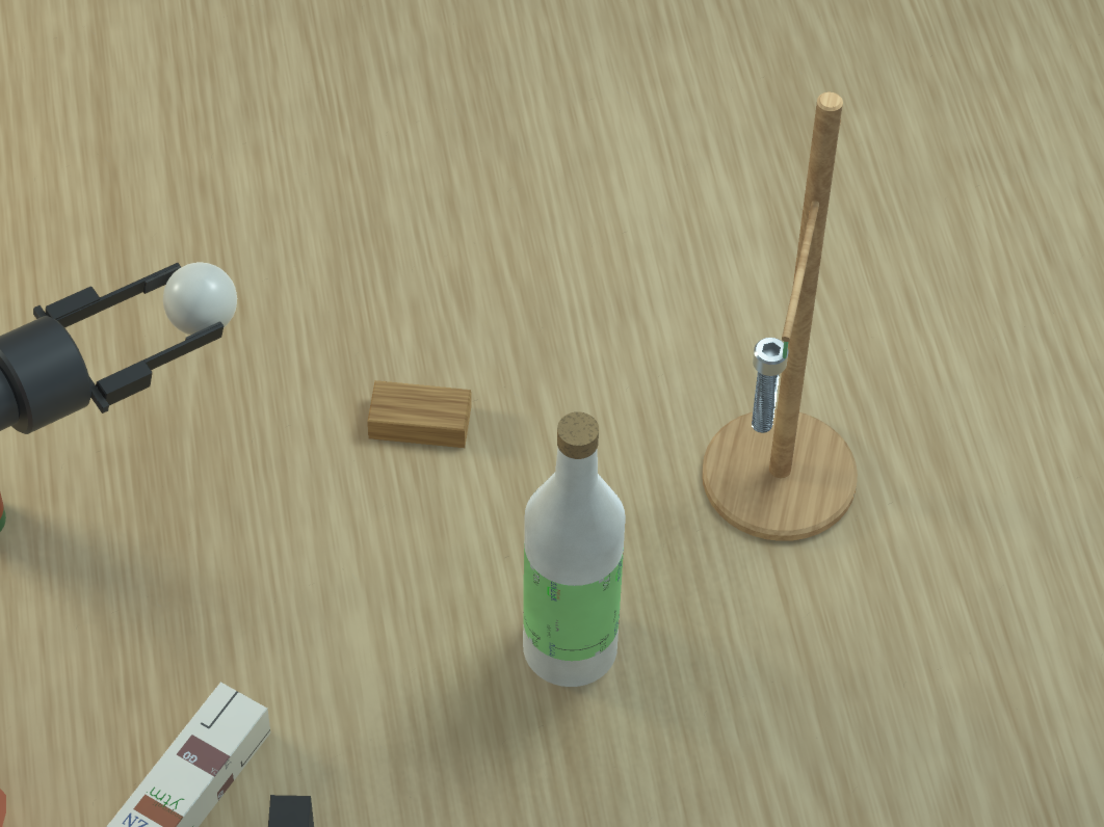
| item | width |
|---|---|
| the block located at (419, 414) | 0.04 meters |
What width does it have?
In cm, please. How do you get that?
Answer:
Real span = 4.0 cm, as given
So the width is 4.0 cm.
